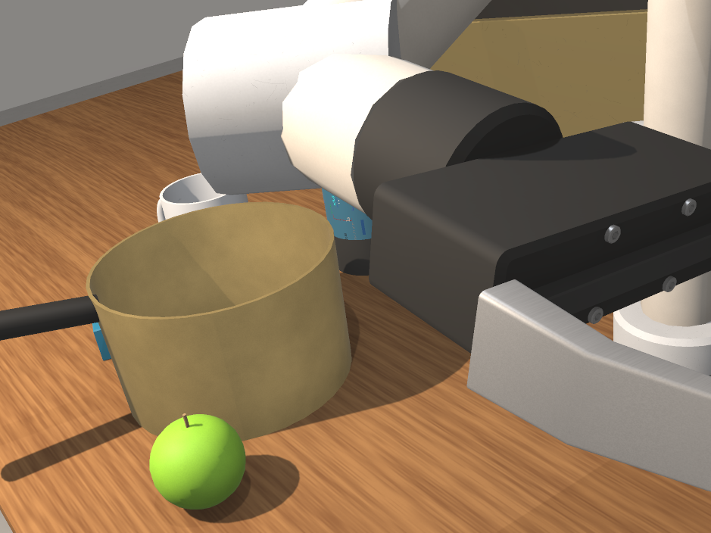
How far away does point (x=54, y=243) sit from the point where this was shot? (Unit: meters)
1.061
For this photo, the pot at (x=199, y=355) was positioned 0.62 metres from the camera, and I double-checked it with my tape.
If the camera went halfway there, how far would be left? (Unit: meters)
0.31
